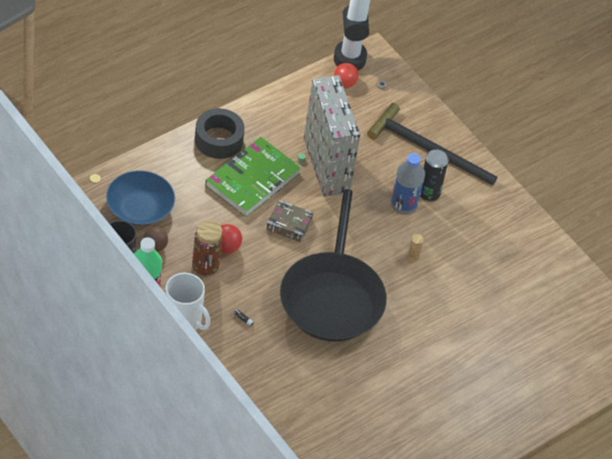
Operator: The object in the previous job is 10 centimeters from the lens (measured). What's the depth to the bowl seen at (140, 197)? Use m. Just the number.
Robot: 5.26
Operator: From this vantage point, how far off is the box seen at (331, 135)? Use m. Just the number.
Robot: 5.16
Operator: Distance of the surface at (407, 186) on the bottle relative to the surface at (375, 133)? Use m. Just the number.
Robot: 0.24
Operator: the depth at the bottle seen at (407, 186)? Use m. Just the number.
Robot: 5.23
